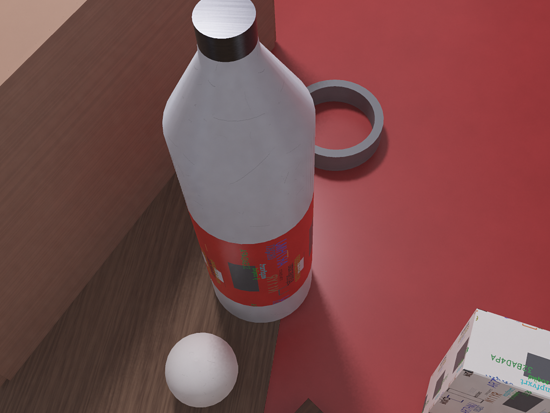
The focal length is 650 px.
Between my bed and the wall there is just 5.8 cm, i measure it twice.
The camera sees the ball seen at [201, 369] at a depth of 47.9 cm.
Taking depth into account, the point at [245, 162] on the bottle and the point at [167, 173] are 28.8 cm apart.
